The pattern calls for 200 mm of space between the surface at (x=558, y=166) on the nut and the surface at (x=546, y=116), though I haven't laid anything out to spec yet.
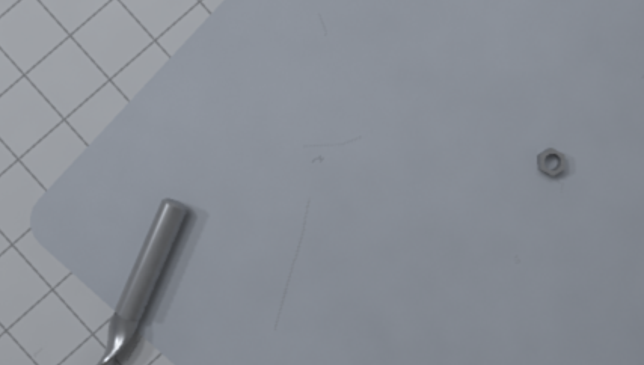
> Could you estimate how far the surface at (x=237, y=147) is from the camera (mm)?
272 mm
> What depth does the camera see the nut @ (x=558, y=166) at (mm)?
263 mm
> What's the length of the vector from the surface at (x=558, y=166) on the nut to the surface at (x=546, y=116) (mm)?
20 mm
